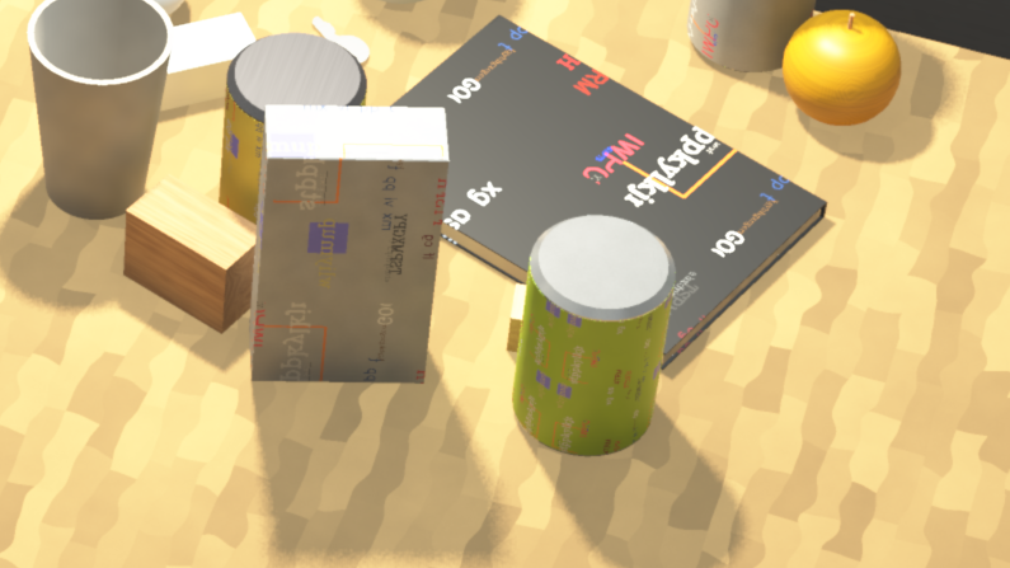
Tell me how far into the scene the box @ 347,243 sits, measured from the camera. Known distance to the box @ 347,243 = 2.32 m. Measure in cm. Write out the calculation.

Depth ≈ 232.0 cm, as given
No estimate is needed, so the answer is 232.0 cm.
